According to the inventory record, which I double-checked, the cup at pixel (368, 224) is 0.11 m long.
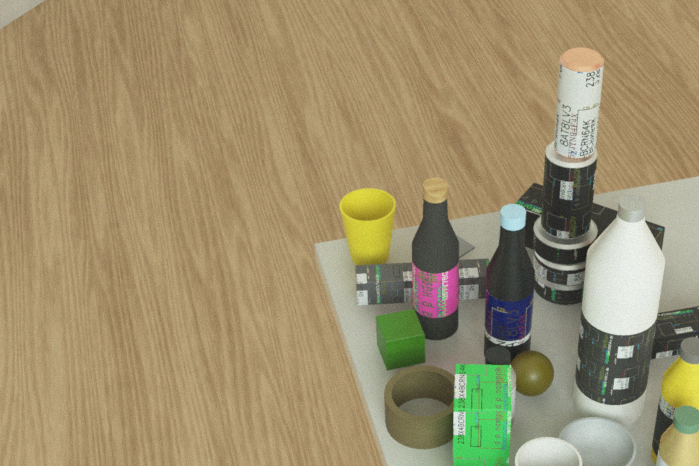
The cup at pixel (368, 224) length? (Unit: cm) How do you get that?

Physical span ≈ 11.0 cm (given)
Answer: 11.0 cm
